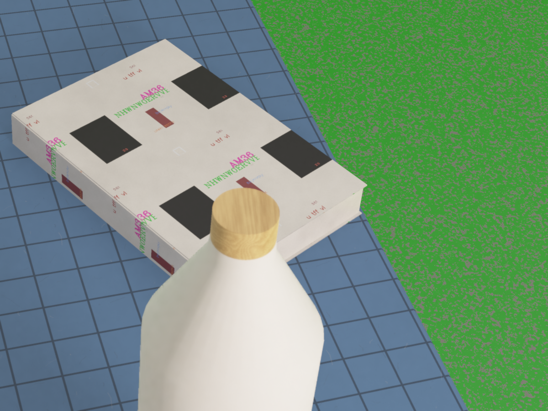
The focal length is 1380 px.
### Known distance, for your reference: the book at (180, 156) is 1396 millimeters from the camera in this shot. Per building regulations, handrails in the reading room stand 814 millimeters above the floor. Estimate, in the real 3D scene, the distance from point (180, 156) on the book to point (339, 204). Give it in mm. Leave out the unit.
168

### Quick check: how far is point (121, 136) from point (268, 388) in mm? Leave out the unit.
617

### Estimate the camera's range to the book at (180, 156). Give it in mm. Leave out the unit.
1396

